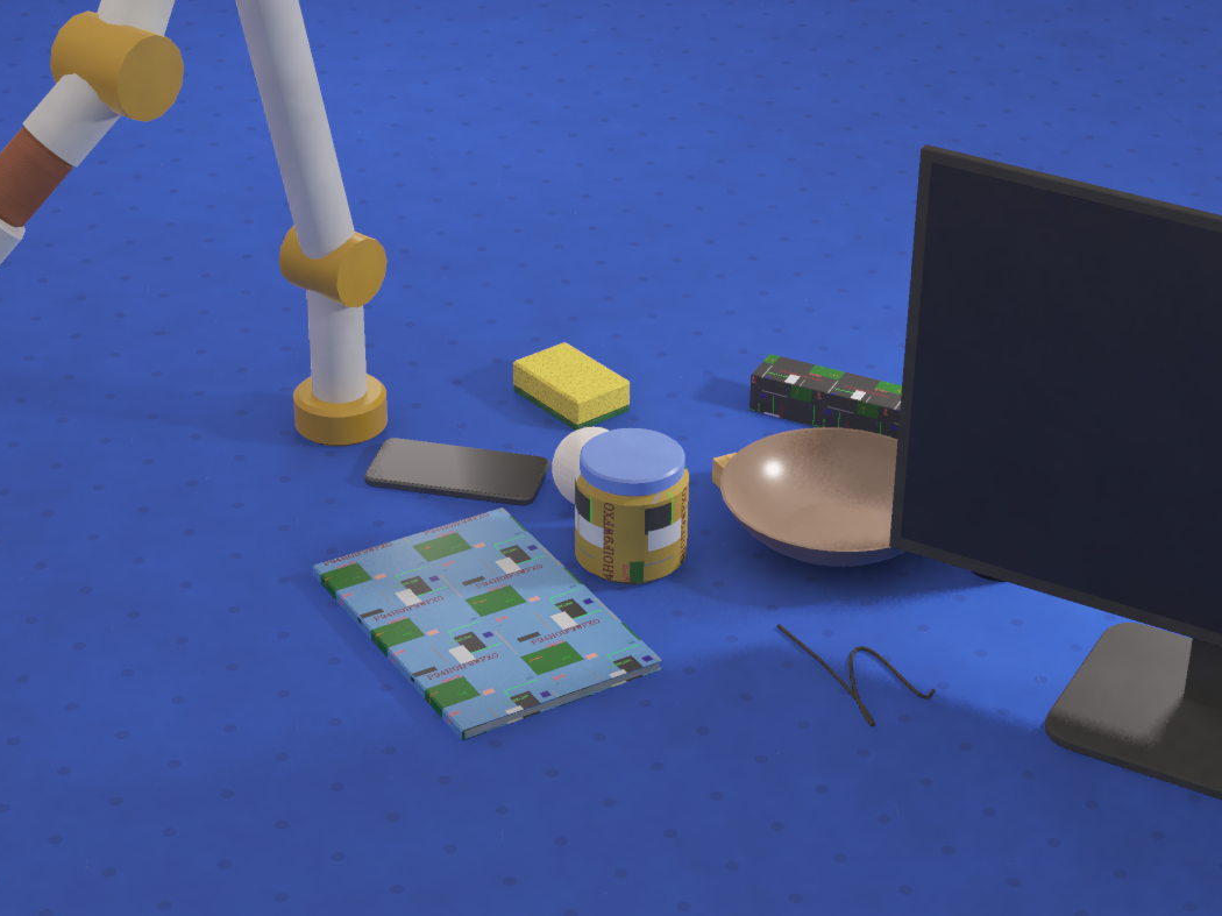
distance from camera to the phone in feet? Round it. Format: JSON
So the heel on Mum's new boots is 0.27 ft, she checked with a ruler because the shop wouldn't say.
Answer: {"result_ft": 7}
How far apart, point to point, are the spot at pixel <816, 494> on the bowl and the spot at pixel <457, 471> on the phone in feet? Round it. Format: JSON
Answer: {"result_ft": 1}
